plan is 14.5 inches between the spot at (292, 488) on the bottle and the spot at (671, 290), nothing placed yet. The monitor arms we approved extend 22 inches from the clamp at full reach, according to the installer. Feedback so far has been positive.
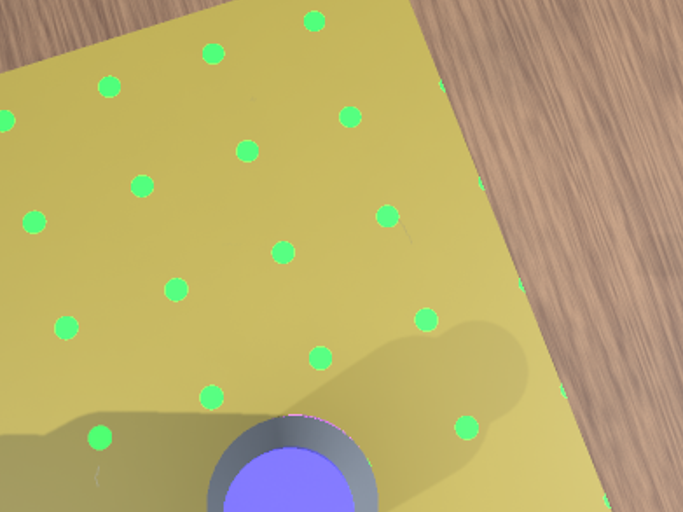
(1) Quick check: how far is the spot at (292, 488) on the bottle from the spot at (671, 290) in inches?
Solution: 6.8 inches or so.
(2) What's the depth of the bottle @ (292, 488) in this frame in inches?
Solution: Close to 8.1 inches.
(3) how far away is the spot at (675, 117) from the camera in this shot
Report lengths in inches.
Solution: Depth: 12.8 inches.
